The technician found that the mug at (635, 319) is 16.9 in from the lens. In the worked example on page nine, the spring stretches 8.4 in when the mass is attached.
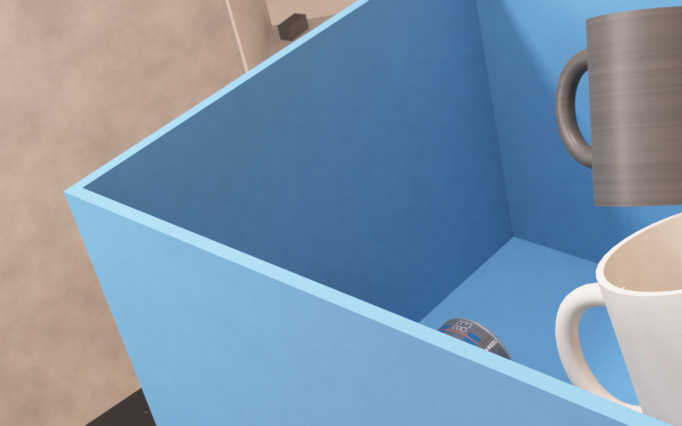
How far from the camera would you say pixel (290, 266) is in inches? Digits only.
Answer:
24.6
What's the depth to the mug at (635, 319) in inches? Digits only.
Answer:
16.9
